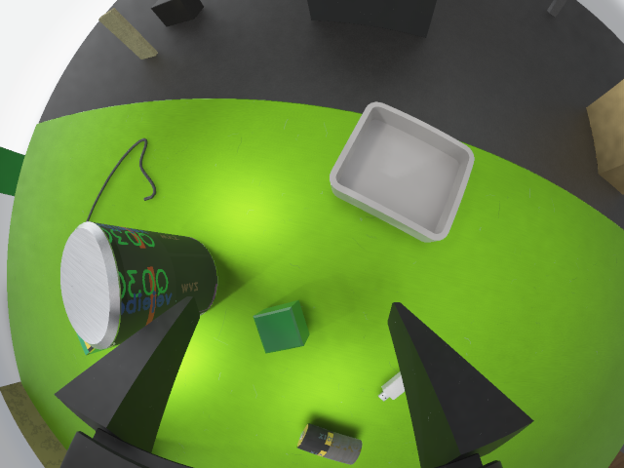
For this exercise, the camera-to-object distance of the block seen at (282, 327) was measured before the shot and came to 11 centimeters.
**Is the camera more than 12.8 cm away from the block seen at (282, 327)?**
No.

